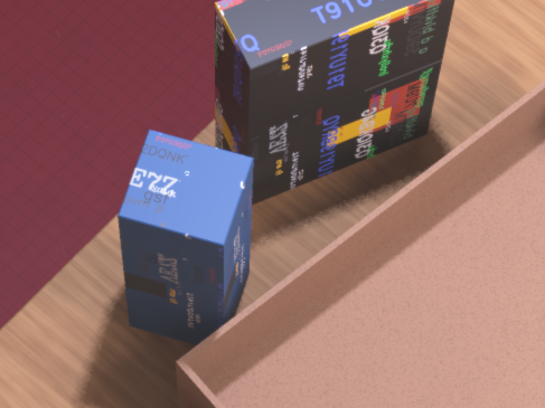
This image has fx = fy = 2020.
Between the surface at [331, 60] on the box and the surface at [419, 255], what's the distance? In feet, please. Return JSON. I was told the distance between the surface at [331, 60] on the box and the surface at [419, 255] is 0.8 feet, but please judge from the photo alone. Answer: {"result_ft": 0.7}
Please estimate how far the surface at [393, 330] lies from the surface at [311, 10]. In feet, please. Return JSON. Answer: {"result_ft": 0.9}
